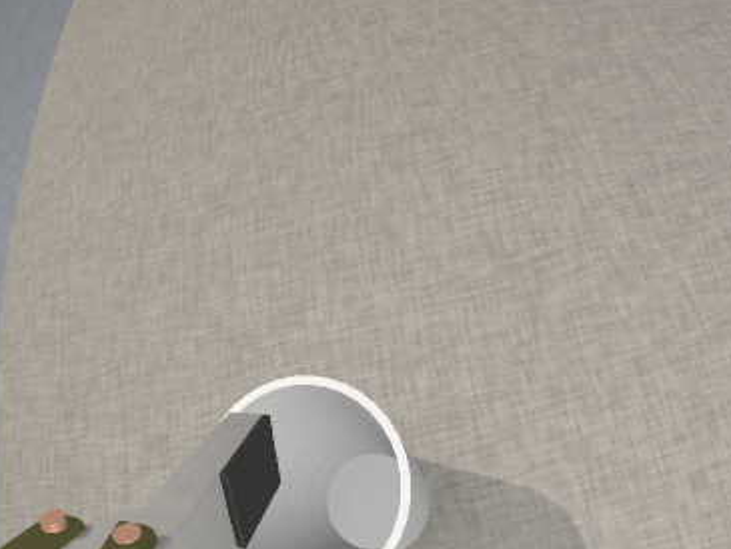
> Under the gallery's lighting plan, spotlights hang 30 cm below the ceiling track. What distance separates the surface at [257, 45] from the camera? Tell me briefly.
41.1 cm from the camera.
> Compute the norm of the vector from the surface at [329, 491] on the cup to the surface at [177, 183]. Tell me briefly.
approx 22.1 cm
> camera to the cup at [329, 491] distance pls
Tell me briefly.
About 26 cm from the camera.
